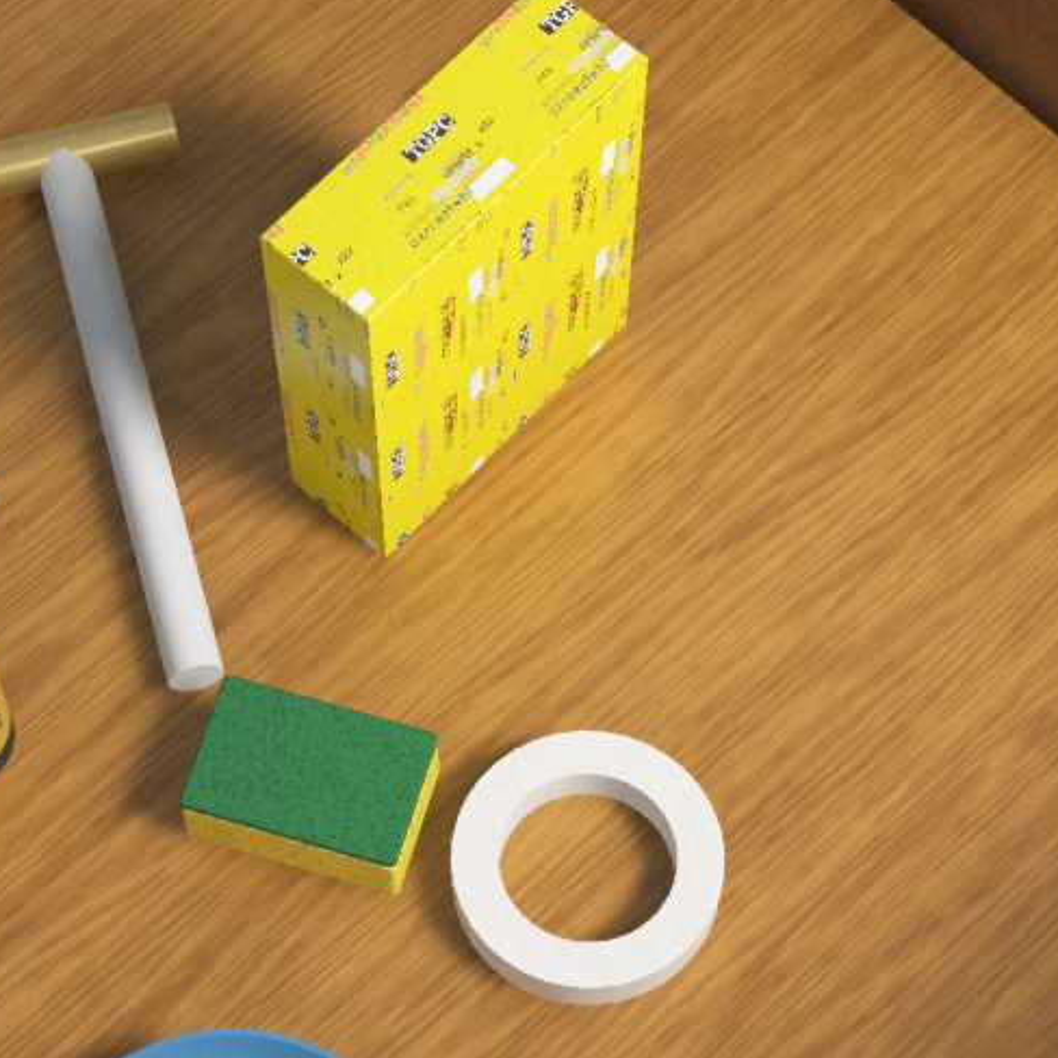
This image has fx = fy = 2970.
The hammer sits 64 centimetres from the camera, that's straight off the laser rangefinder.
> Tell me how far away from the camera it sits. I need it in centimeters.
It's 64 centimetres away.
